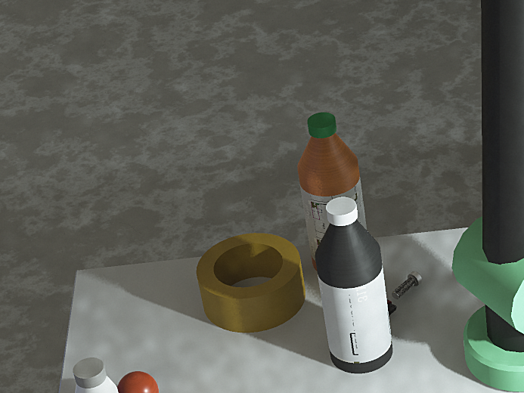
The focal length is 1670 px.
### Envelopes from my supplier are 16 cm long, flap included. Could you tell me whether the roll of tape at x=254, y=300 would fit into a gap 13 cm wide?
Yes.

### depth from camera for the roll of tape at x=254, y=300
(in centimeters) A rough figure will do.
177 cm.

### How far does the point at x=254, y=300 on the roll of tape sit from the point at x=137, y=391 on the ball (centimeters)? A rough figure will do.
17 cm.

